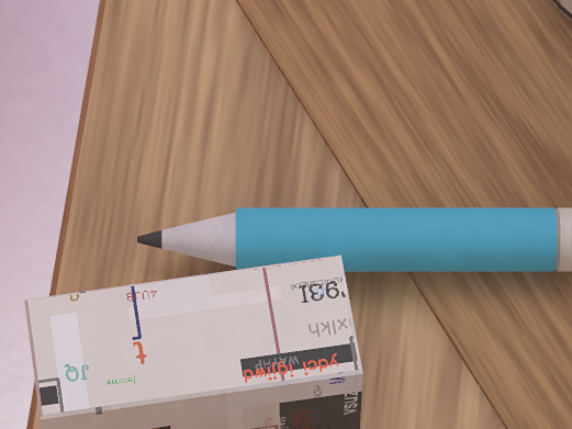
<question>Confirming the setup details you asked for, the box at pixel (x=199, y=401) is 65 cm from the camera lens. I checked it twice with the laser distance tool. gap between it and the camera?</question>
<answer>65 cm</answer>
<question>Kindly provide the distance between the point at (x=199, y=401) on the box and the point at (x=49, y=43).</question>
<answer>88 cm</answer>
